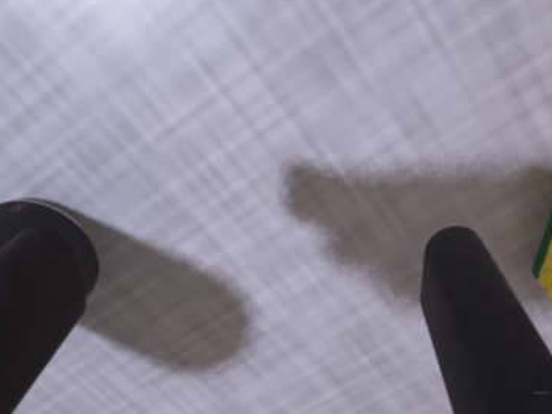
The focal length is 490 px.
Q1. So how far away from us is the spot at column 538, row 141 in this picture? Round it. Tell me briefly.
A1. Roughly 18 centimeters.

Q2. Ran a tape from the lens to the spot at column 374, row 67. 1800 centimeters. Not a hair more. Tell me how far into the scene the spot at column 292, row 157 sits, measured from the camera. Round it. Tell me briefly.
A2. The spot at column 292, row 157 sits about 19 centimeters away.

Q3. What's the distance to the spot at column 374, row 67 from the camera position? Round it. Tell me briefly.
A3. About 17 centimeters, going by the photo. Is 1800 centimeters a typo?

